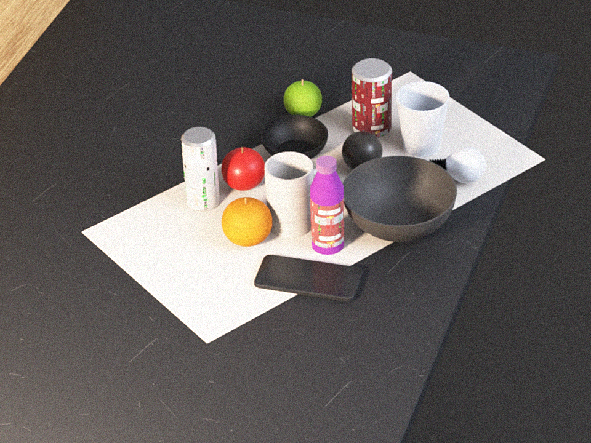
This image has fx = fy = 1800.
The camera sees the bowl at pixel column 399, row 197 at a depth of 2.87 m.
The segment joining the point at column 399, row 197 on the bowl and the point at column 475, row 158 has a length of 0.14 m.
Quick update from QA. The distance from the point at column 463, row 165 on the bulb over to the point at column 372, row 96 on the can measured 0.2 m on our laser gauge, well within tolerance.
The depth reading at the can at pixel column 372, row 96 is 2.95 m.
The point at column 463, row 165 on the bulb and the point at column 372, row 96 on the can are 0.2 m apart.
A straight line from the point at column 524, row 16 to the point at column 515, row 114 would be 1.59 m long.
